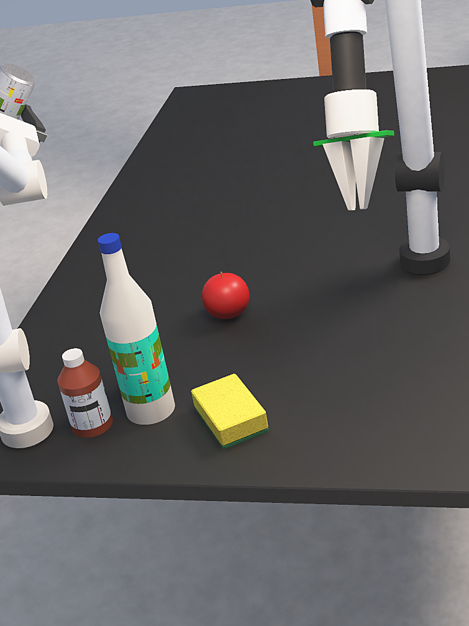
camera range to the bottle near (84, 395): 148cm.
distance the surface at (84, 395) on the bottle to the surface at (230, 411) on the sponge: 22cm.
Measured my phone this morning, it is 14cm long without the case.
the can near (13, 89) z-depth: 176cm.
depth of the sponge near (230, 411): 146cm.
